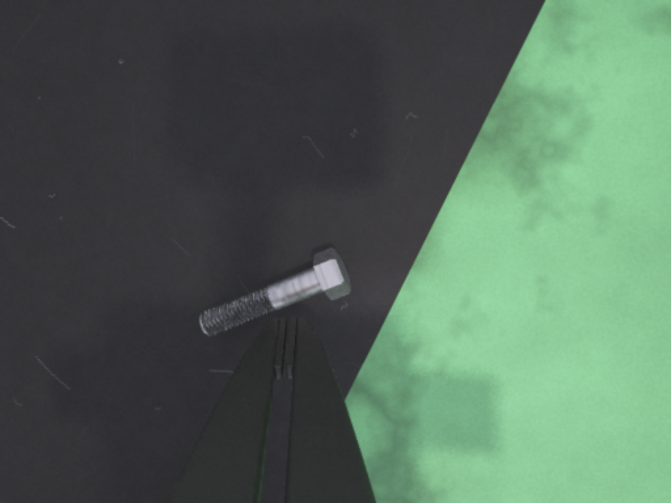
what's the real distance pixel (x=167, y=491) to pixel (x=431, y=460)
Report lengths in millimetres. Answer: 86
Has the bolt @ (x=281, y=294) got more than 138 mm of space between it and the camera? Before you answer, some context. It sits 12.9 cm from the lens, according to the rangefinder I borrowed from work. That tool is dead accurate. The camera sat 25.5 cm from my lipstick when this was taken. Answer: No.
